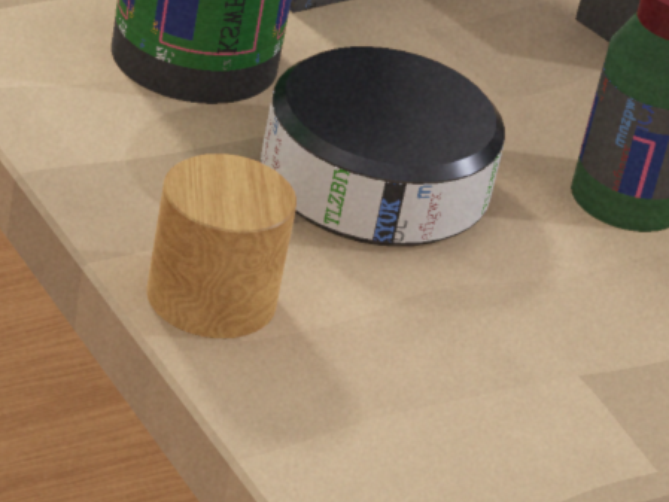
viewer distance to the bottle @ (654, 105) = 93.7 cm
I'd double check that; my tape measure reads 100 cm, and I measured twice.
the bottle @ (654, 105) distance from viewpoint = 100 cm
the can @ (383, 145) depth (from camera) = 98.4 cm
